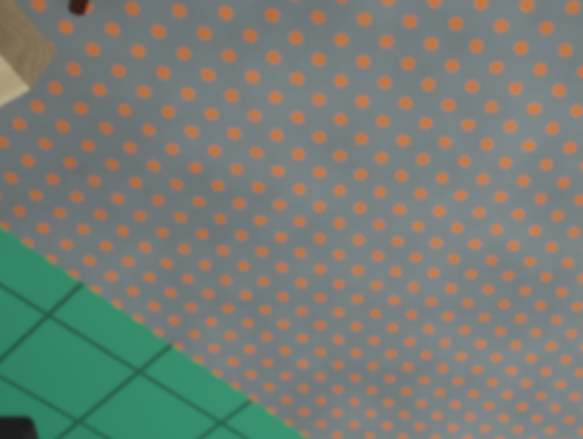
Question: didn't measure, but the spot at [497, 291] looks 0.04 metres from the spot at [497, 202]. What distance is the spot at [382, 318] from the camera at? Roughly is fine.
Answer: approximately 0.46 metres

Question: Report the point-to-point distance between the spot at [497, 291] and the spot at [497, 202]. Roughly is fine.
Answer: approximately 0.05 metres

